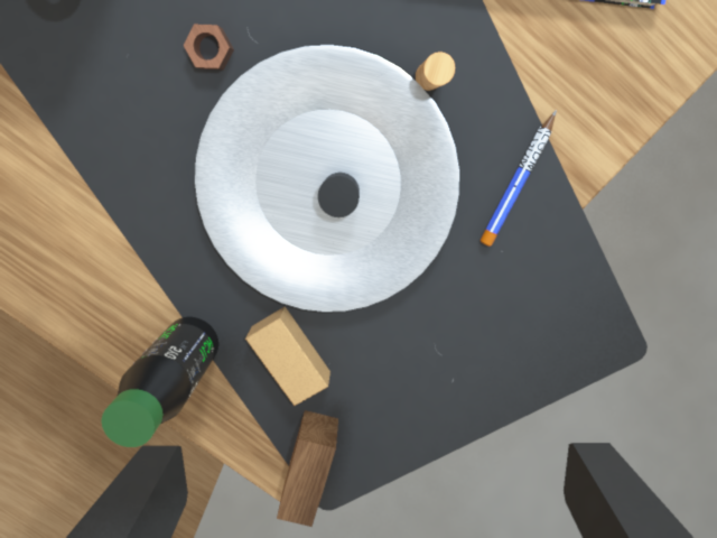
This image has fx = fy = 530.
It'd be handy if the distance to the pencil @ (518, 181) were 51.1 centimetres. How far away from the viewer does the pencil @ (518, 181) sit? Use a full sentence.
The range from the camera to the pencil @ (518, 181) is 36.8 centimetres.
